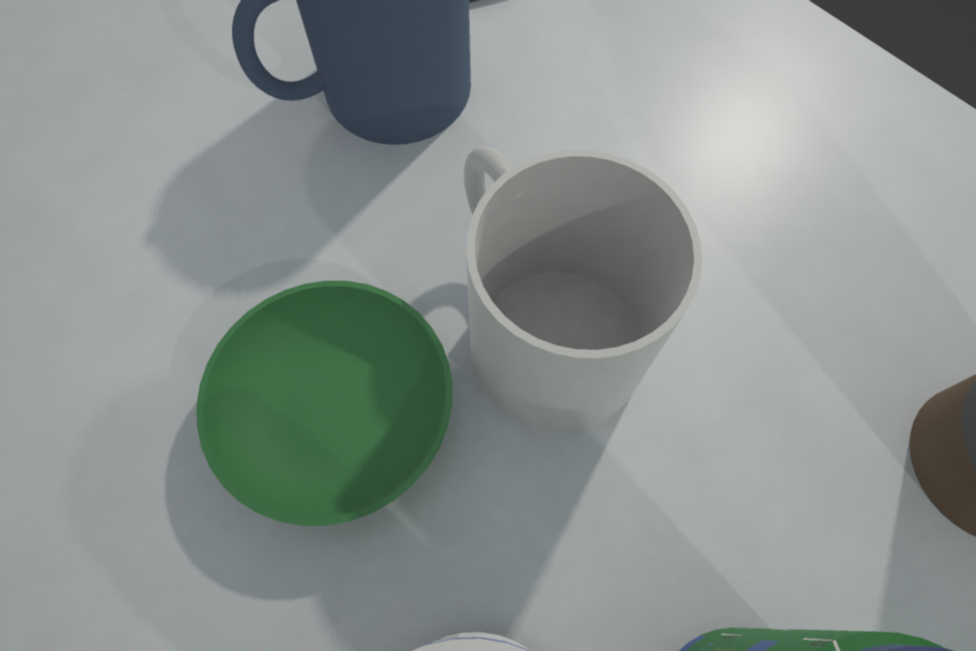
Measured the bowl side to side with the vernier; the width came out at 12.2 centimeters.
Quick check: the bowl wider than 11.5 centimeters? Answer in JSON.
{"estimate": true}
